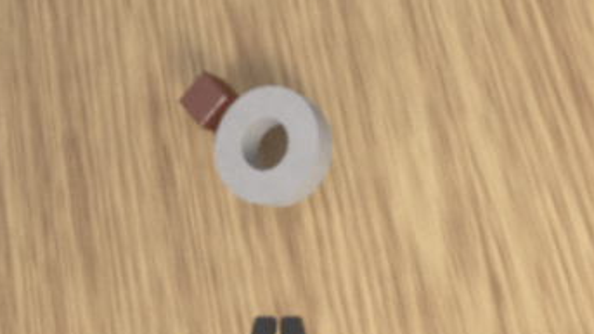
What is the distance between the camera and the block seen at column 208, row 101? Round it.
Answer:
45 cm
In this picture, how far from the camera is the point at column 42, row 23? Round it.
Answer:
56 cm
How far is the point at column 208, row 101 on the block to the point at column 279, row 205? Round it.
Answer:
8 cm
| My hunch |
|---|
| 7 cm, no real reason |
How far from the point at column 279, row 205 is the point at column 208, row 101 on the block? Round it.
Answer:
8 cm
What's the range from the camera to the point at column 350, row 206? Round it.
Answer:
42 cm
